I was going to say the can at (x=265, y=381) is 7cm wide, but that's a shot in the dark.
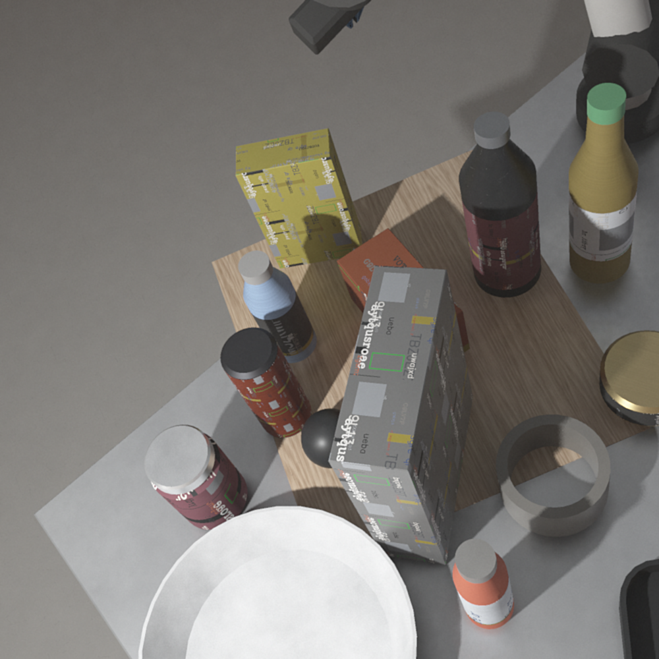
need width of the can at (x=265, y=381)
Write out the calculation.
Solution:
Depth ~ 82.8 cm
Opposite edges: (243, 398), (290, 367)
Span in the image = sqrt((290 - 243)**2 + (398 - 367)**2) = 56 px
Focal length ~ 910 px
True span = depth * span in the image / focal length = 82.8 * 56 / 910 = 5.1 cm
